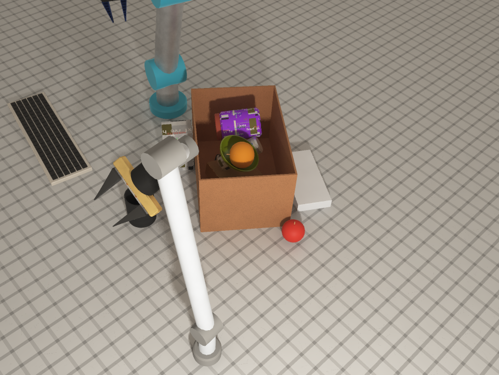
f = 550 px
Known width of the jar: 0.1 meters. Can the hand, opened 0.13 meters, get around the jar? Yes
